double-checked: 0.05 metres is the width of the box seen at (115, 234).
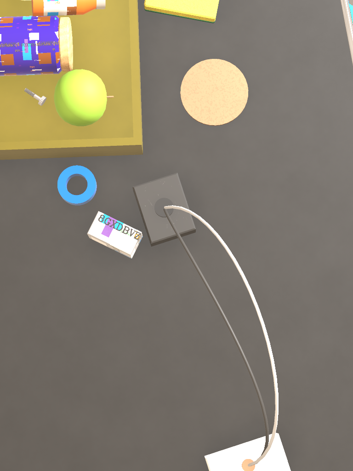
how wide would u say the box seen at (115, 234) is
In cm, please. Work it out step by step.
True span ≈ 5.0 cm (your figure)
Answer: 5.0 cm
